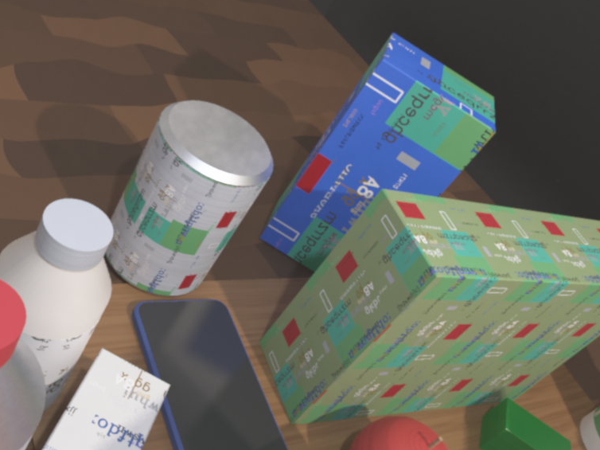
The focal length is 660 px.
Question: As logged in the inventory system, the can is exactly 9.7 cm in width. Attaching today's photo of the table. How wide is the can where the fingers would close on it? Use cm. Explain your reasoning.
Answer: Actual size = 9.7 cm, as given
Answer: 9.7 cm
